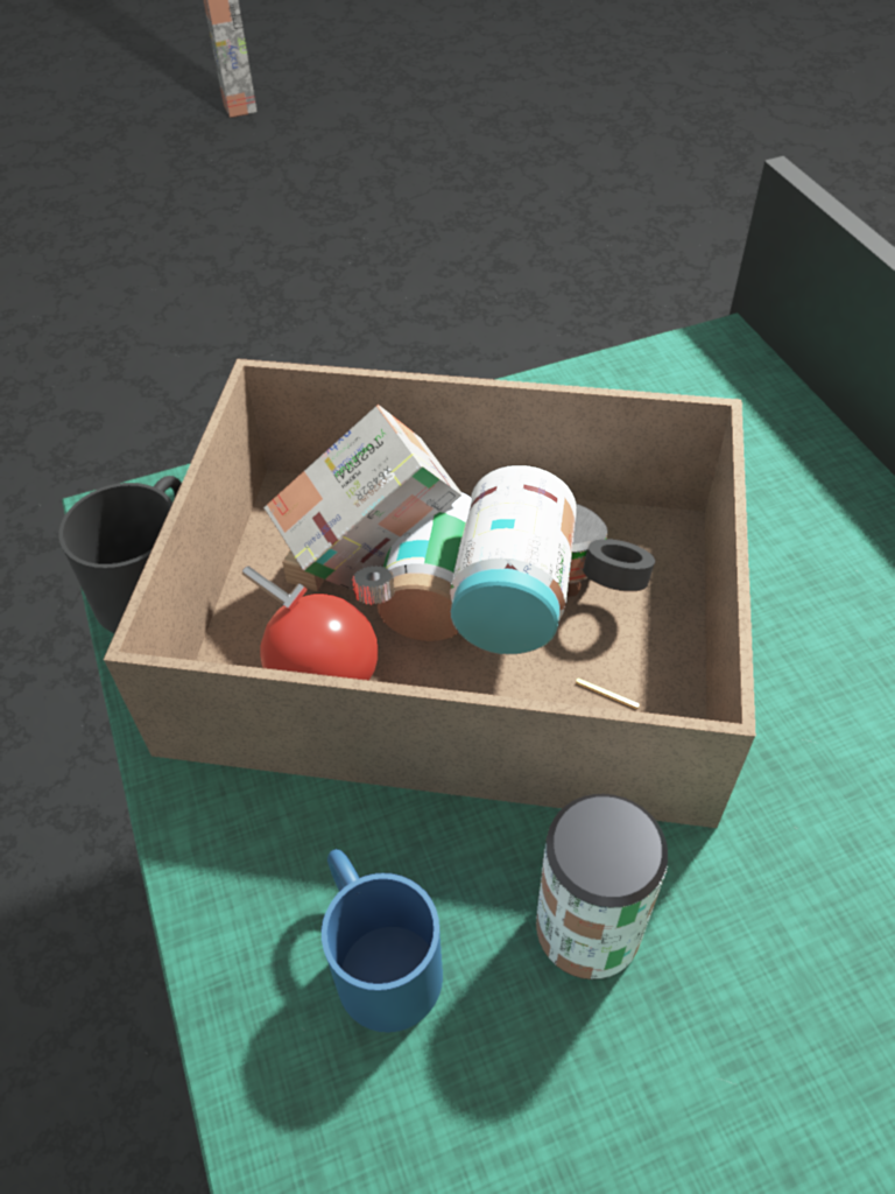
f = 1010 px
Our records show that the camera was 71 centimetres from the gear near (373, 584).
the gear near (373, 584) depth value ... 71 centimetres
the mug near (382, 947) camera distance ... 63 centimetres
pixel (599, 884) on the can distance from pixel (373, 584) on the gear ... 27 centimetres
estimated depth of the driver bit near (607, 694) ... 74 centimetres
